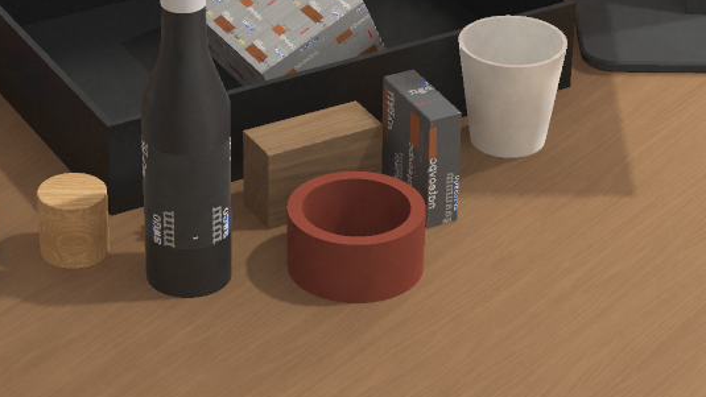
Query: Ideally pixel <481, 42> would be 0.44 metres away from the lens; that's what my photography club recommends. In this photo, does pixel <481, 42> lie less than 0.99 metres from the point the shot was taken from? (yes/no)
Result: No.
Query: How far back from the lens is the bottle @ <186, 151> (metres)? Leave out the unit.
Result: 1.71
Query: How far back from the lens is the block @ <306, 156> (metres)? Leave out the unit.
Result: 1.84
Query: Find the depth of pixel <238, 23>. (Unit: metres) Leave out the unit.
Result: 1.98
